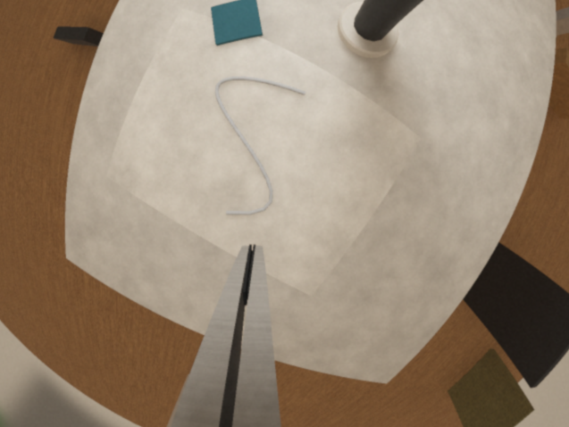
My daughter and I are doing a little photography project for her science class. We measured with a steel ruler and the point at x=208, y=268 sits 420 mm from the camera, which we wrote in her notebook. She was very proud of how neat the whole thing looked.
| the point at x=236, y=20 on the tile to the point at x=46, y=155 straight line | 1962 mm |
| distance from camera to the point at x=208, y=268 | 420 mm |
